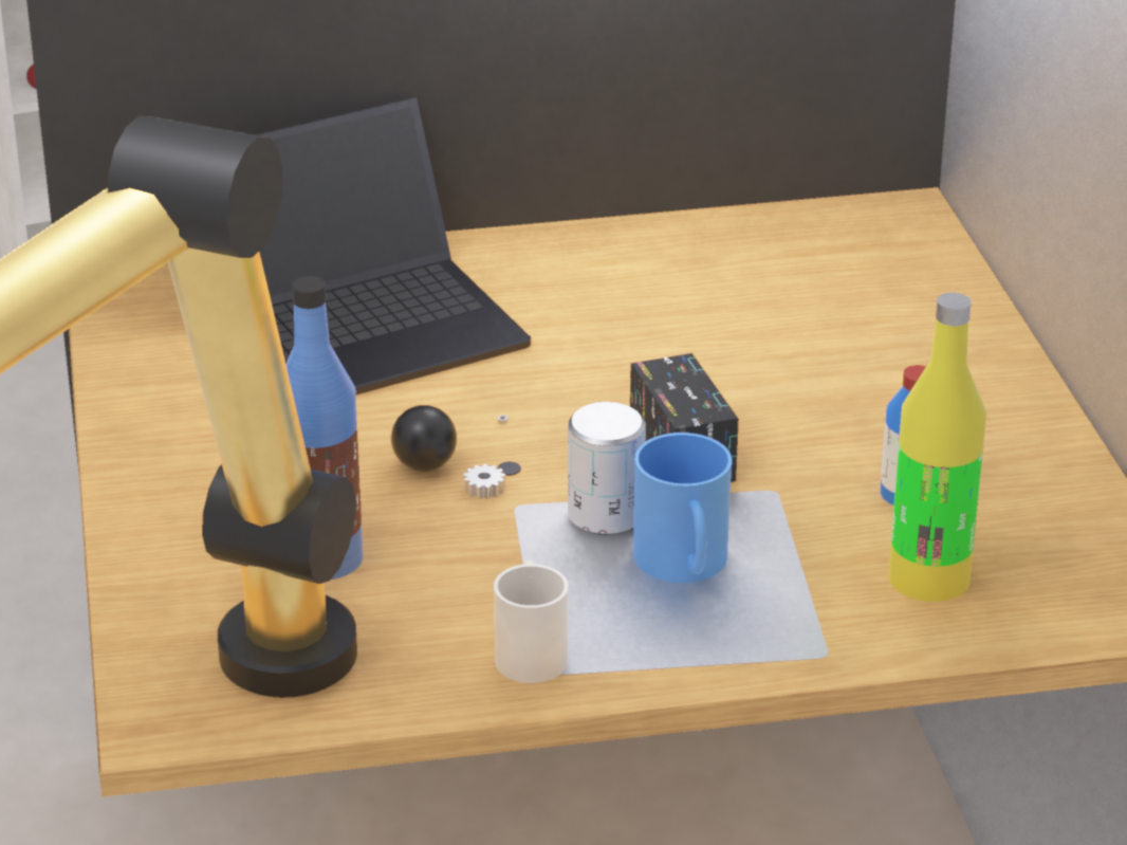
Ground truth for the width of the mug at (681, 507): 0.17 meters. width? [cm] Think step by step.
True span ≈ 17.0 cm, as given
So the width is 17.0 cm.
